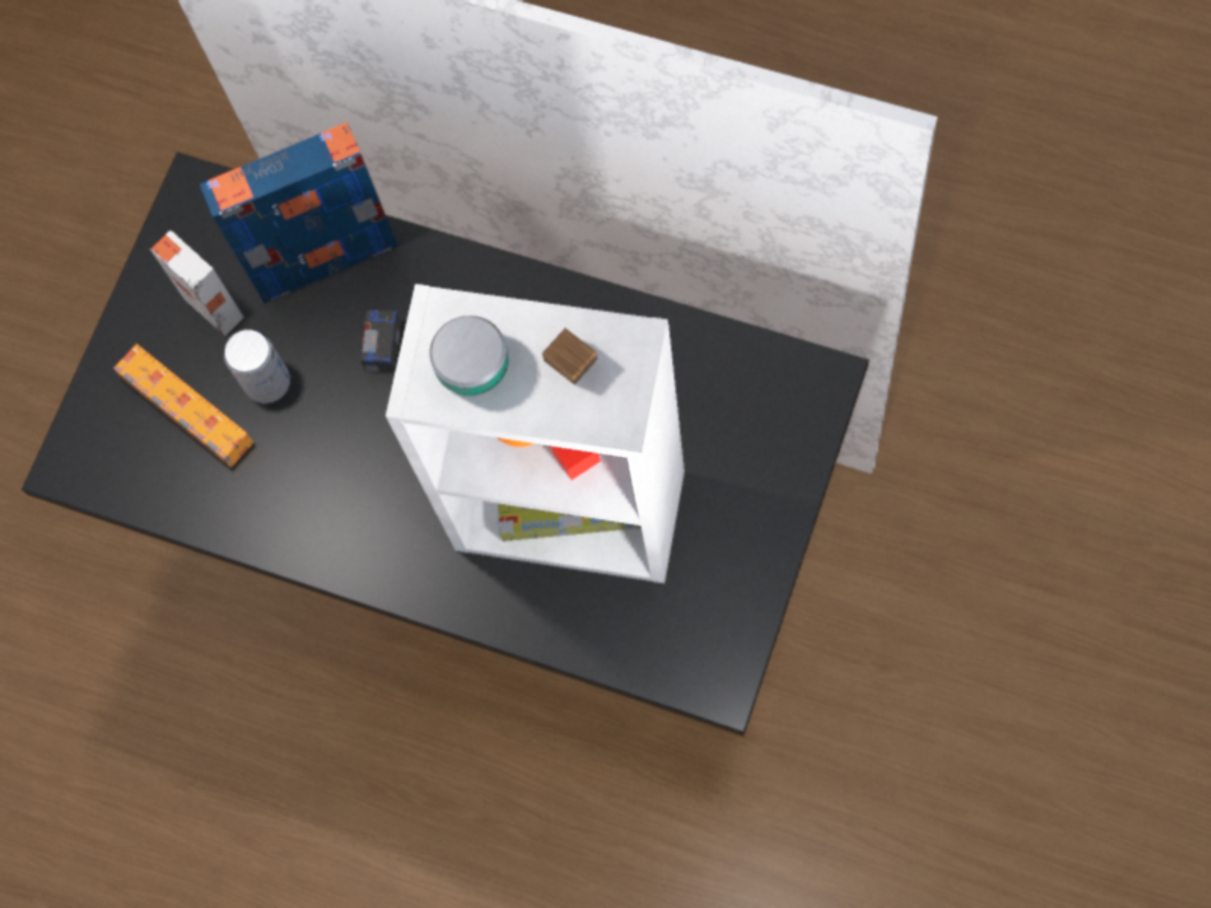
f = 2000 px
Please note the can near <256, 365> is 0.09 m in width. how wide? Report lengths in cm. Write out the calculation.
True size ≈ 9.0 cm (from the question)
No estimate is needed, so the answer is 9.0 cm.
